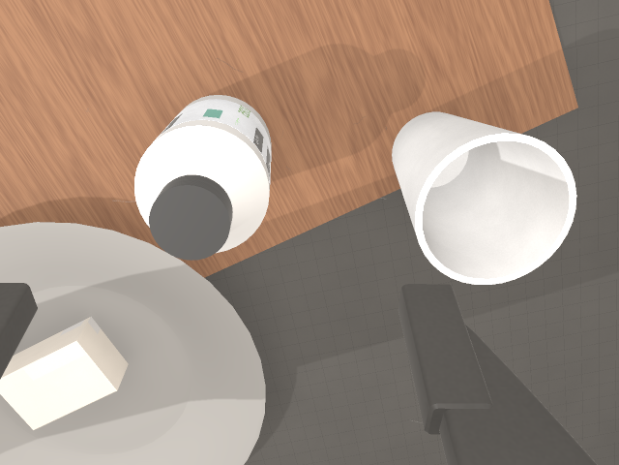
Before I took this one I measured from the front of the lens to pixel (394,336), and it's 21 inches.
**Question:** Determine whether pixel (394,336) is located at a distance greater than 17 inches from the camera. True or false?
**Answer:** True.

